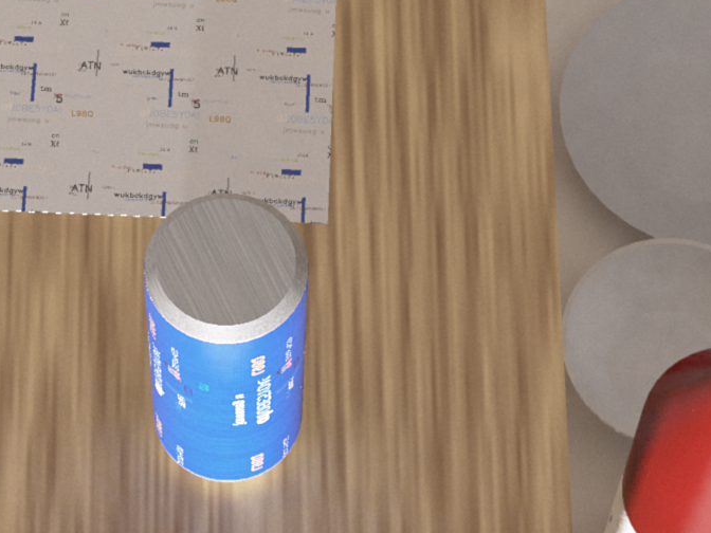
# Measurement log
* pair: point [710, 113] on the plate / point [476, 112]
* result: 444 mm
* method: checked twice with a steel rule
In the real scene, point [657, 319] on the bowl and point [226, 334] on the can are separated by 544 mm, point to point.
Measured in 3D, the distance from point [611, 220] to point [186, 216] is 552 mm.
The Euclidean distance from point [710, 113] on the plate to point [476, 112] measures 444 mm.
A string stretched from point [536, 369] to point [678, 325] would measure 428 mm.
